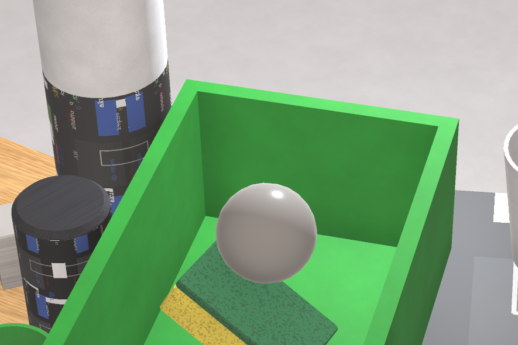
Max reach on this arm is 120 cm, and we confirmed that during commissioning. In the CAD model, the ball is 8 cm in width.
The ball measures 8 cm across.
